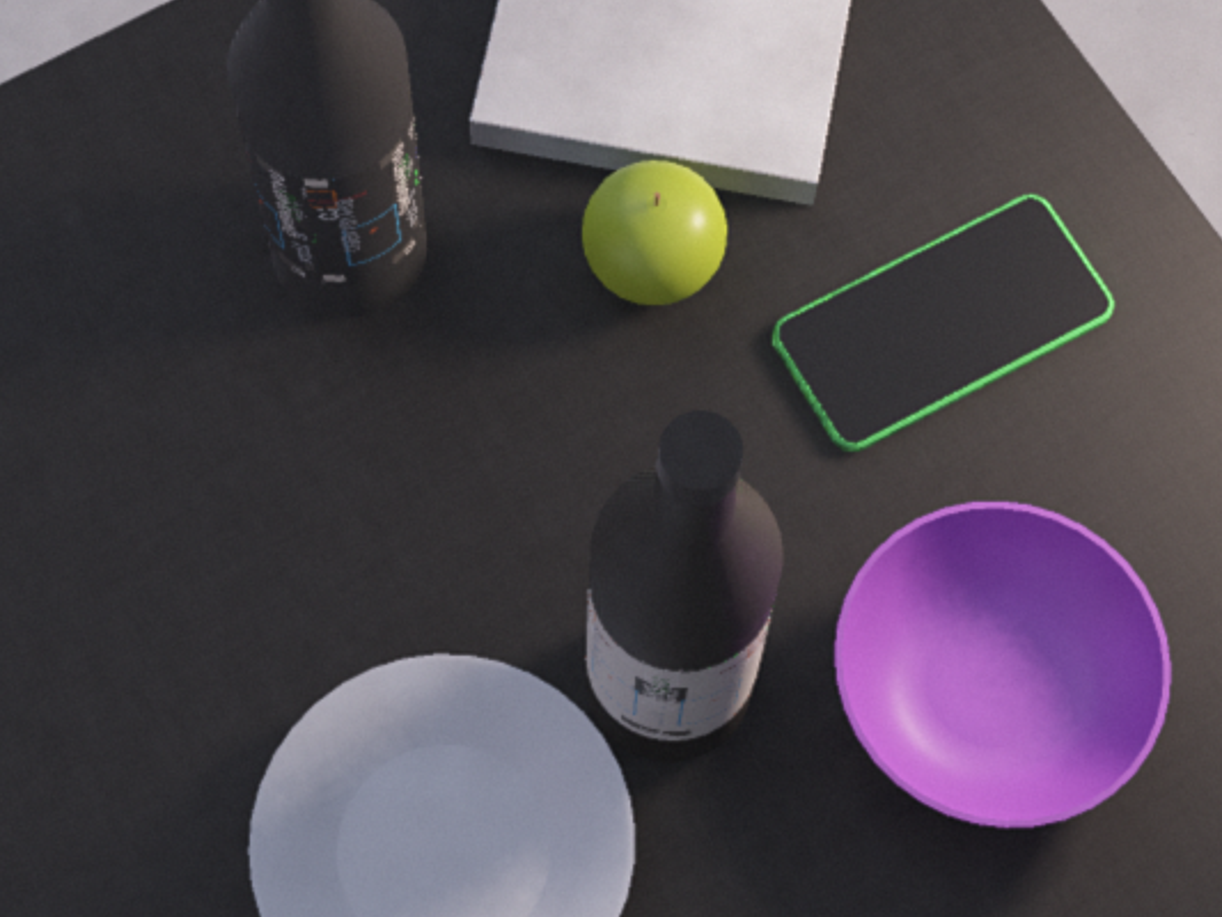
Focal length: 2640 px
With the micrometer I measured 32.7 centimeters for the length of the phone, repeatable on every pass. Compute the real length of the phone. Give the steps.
Actual size = 32.7 cm, as given
So the length is 32.7 cm.
